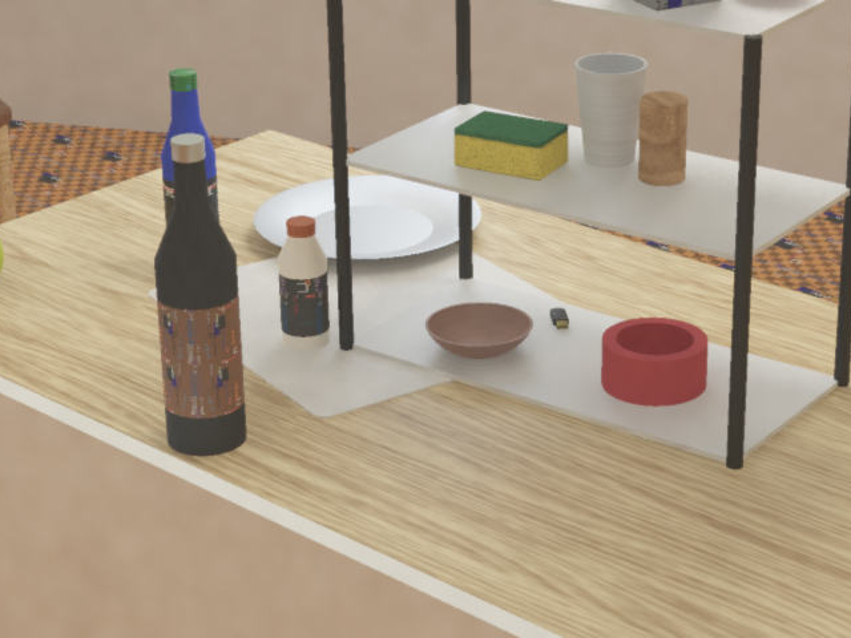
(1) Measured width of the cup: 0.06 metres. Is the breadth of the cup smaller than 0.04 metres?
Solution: no
